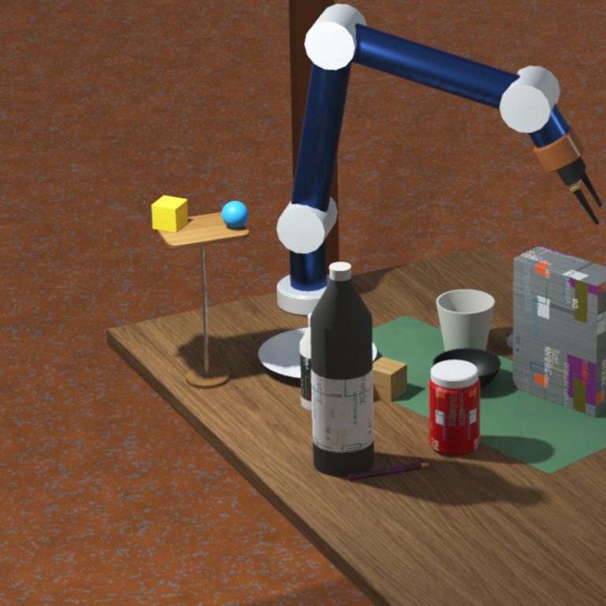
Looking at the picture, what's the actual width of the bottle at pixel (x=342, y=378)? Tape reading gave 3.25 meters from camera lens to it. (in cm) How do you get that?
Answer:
Depth ~ 325.0 cm, as given
Opposite edges: (311, 370), (372, 369)
Span in pixels = sqrt((372 - 311)**2 + (370 - 369)**2) = 61 px
Focal length ~ 3120 px
Actual span = depth * span in pixels / focal length = 325.0 * 61 / 3120 = 6.4 cm
